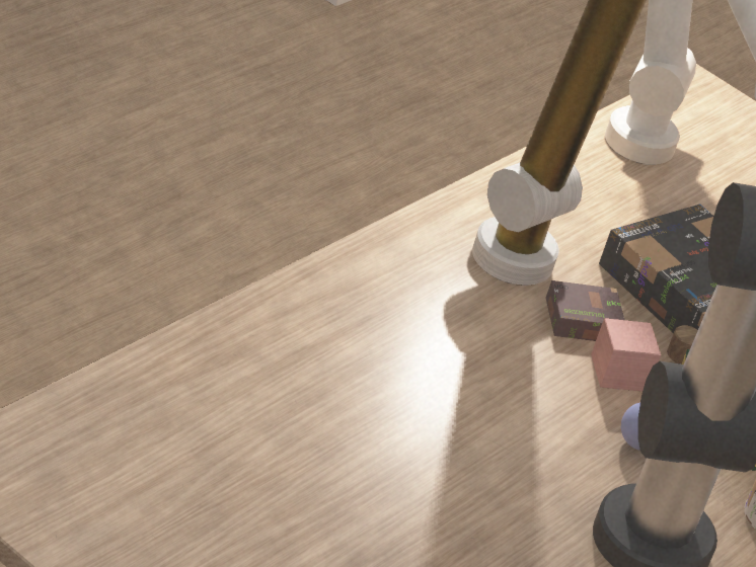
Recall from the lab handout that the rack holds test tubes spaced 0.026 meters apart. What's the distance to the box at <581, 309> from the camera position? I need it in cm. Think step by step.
True span ~ 9.3 cm
Edges: (549, 307), (623, 317)
Apparent span = sqrt((623 - 549)**2 + (317 - 307)**2) = 75 px
Focal length ~ 2380 px
Distance from the camera = focal length * true span / apparent span = 2380 * 9.3 / 75 = 295.1 cm
